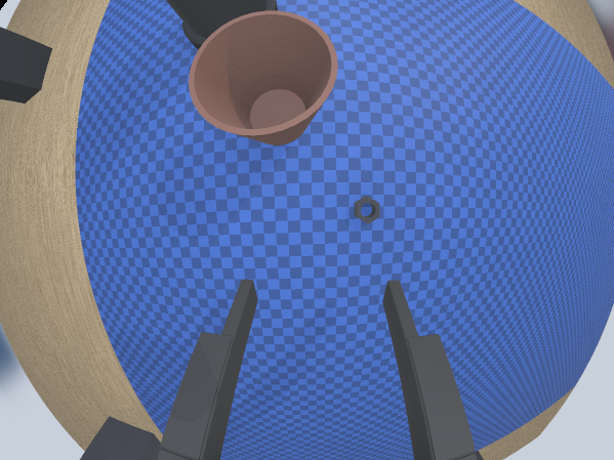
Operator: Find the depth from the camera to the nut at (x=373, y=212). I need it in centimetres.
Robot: Approx. 19 cm.
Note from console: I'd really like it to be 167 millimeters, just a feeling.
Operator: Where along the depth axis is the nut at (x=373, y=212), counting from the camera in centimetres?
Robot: Approx. 19 cm.
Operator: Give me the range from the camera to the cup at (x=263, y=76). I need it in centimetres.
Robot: Approx. 15 cm.
